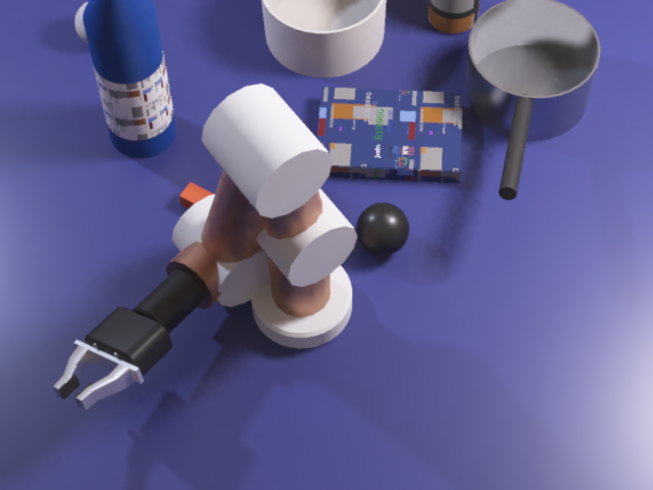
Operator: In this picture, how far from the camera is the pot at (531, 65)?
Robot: The pot at (531, 65) has a depth from the camera of 6.5 ft.
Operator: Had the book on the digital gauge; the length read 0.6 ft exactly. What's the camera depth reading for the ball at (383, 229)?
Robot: Seen from the camera, the ball at (383, 229) lies at a depth of 5.8 ft.
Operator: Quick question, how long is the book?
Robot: Along its longest axis, the book measures 0.6 ft.
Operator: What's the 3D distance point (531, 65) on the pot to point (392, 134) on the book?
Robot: As the crow flies, point (531, 65) on the pot to point (392, 134) on the book is 0.8 ft.
